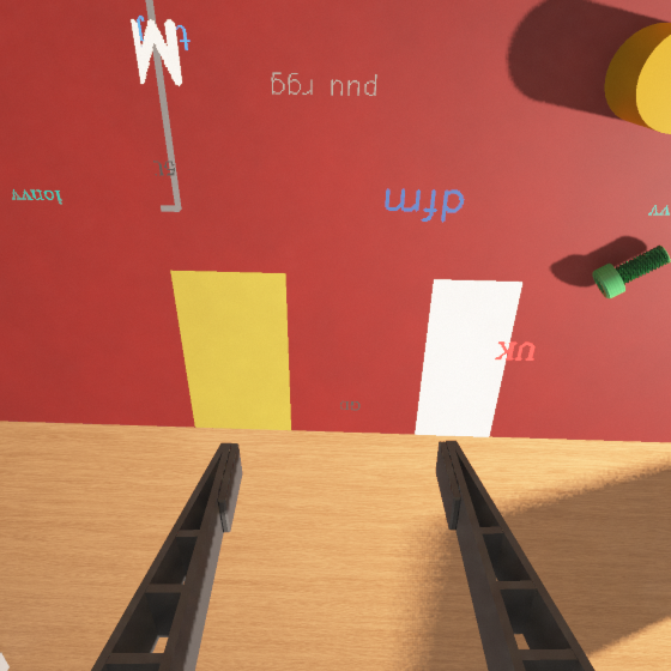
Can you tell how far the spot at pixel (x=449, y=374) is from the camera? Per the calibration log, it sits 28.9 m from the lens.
About 28.9 cm, going by the photo. Is 28.9 m a typo?
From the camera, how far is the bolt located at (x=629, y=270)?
Approx. 24.3 cm
